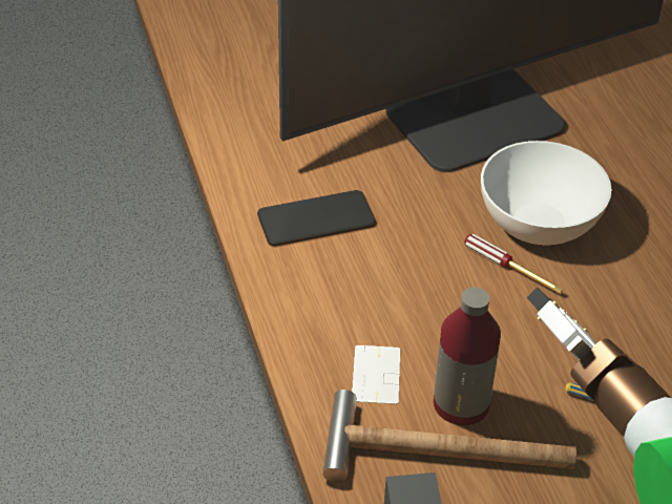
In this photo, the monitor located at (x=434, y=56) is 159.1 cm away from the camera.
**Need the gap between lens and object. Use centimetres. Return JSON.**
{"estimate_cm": 159.1}

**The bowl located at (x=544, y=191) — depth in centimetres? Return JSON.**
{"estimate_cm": 159.7}

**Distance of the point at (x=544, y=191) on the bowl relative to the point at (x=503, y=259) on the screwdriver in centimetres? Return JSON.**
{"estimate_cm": 13.6}

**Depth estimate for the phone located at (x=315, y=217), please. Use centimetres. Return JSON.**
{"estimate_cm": 156}

